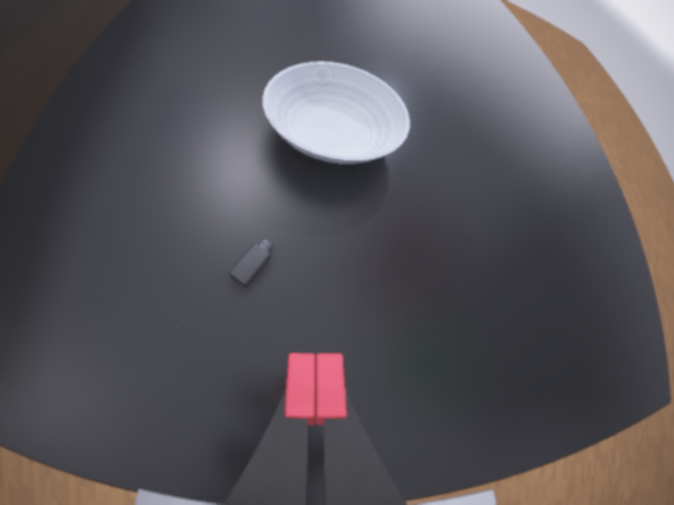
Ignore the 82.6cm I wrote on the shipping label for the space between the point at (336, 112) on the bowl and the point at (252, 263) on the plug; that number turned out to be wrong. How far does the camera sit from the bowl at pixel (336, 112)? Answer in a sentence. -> The bowl at pixel (336, 112) has a depth from the camera of 27.8cm.
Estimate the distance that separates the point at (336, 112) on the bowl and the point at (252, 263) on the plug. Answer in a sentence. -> A string stretched from the point at (336, 112) on the bowl to the point at (252, 263) on the plug would measure 15.8cm.
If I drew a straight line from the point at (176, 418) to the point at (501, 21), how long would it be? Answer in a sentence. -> A string stretched from the point at (176, 418) to the point at (501, 21) would measure 80.8cm.
